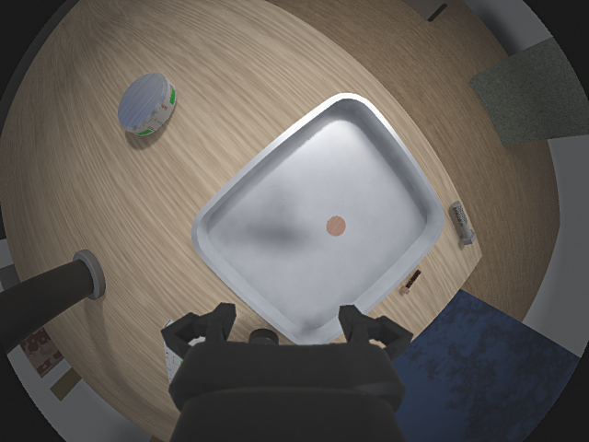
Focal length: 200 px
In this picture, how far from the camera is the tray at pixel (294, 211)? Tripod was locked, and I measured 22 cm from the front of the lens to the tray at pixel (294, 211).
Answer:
22 cm
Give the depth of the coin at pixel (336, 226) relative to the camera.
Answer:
22 cm
